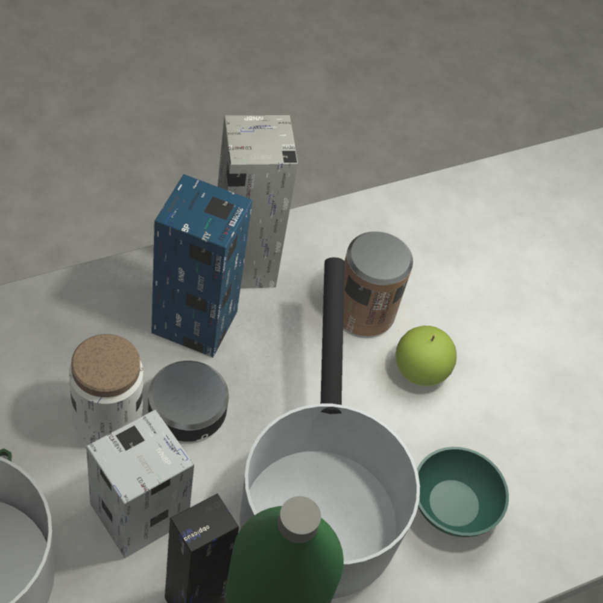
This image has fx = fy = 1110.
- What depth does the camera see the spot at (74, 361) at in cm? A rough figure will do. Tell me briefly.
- I'd estimate 109 cm.
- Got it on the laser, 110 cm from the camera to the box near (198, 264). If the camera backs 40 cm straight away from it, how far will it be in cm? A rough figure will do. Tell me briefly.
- Going by the figure you gave, it's 150 cm.
